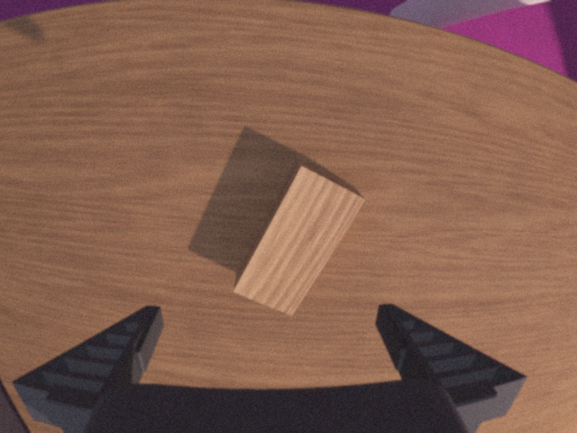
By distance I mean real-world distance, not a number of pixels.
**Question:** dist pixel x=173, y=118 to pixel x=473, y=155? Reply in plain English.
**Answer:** Roughly 22.8 cm in a straight line.

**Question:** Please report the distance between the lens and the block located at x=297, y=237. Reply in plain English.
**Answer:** Close to 22.6 cm.

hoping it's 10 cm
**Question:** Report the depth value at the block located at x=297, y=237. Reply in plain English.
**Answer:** Maybe 22.6 cm.

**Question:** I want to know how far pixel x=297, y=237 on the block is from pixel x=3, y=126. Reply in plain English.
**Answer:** 25.8 cm

